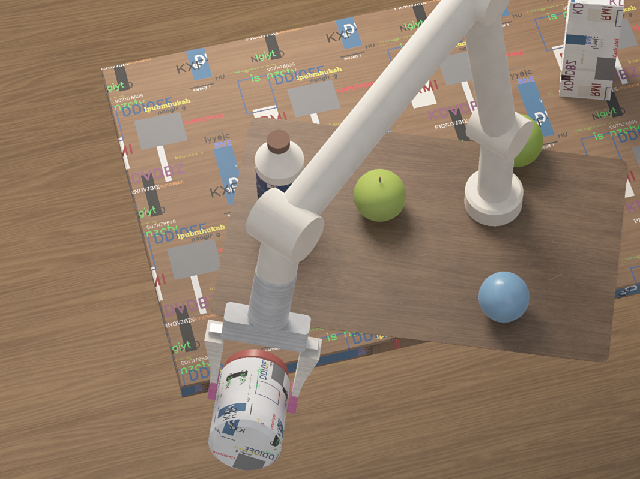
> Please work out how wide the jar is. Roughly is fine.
8 centimetres
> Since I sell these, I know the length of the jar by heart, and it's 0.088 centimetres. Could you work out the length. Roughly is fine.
0.088 centimetres can't be right. It looks like about 15 centimetres.
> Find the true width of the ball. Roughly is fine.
7 centimetres
